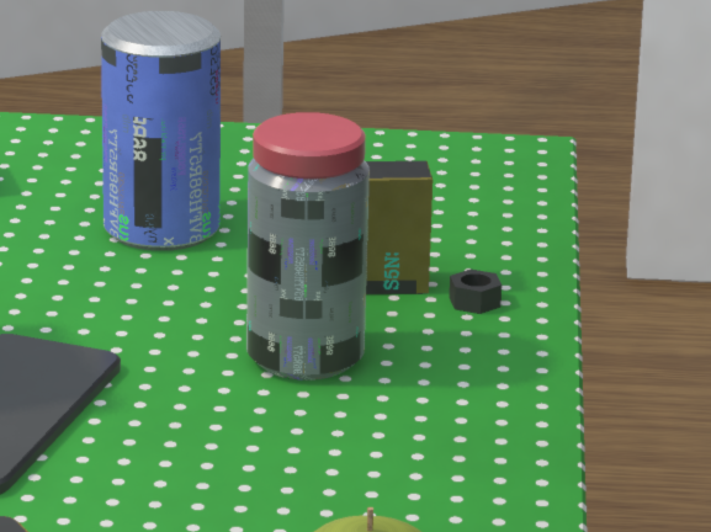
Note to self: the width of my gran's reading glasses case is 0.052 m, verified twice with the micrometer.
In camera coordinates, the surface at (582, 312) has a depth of 3.62 m.
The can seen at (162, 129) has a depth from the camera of 1.58 m.
